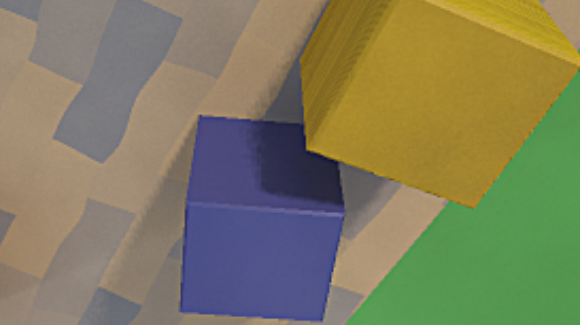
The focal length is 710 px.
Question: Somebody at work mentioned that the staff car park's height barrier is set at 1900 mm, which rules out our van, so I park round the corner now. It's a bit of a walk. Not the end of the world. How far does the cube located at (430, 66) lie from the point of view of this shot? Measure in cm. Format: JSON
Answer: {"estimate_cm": 13.8}

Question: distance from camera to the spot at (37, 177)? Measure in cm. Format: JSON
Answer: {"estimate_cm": 20.4}

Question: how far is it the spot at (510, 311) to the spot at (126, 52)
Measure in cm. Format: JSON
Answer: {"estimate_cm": 15.2}

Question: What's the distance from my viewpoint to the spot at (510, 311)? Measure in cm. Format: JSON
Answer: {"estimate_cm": 24.3}

